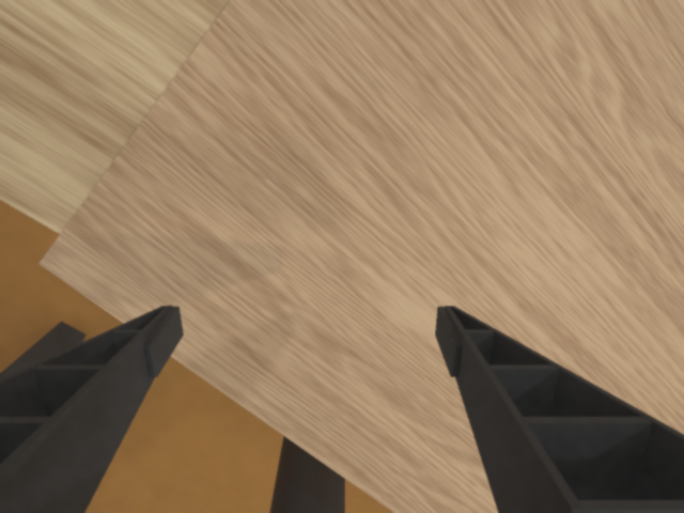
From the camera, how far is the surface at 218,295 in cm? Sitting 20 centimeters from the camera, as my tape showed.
20
